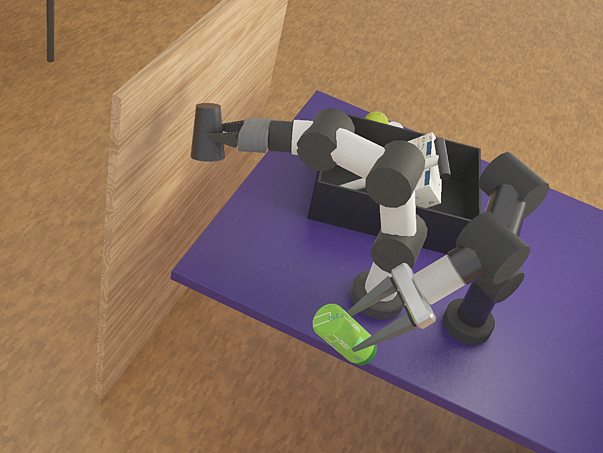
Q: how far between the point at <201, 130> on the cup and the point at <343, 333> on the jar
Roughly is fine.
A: ~0.6 metres.
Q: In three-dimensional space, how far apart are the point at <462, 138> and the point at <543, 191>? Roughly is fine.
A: ~2 metres.
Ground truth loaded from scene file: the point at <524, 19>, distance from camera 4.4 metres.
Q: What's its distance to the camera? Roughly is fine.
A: 4.4 metres.
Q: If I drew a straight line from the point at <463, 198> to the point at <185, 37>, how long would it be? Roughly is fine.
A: ~0.9 metres.
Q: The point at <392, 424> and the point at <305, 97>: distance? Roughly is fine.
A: ~1.6 metres.
